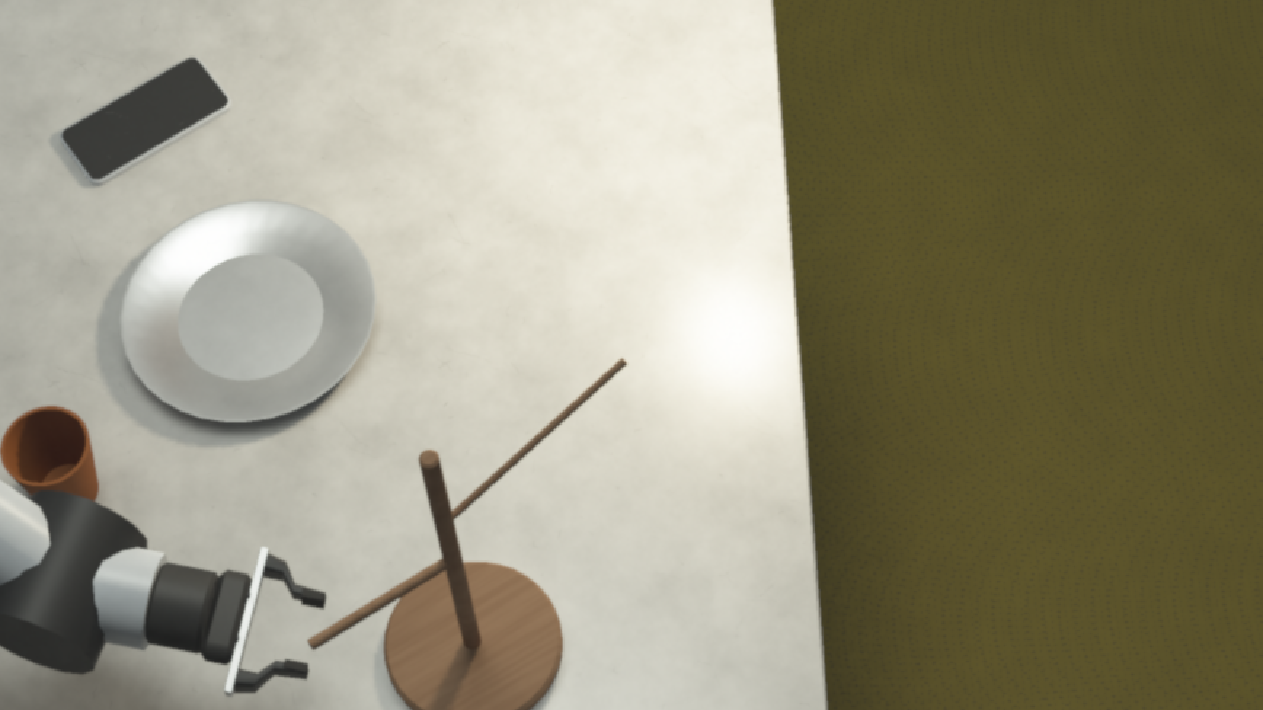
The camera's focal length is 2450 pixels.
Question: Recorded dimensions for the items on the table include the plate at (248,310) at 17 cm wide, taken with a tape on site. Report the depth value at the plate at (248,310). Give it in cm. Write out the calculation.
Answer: Real span = 17.0 cm (from the question)
Endpoints: (121, 311), (374, 311)
Apparent span = 374 - 121 = 253 px
Distance = focal length · real span / apparent span = 2450 · 17.0 / 253 = 164.6 cm
